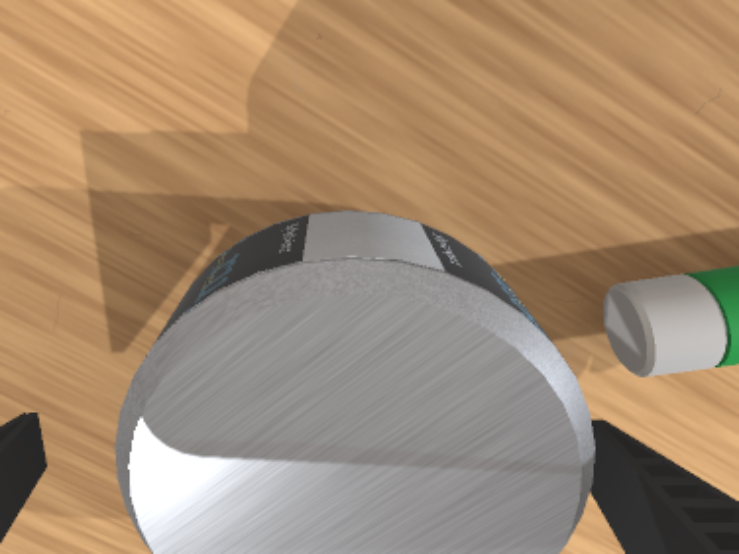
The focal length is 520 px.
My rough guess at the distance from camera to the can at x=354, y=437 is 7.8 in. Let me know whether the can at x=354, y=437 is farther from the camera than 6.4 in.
no
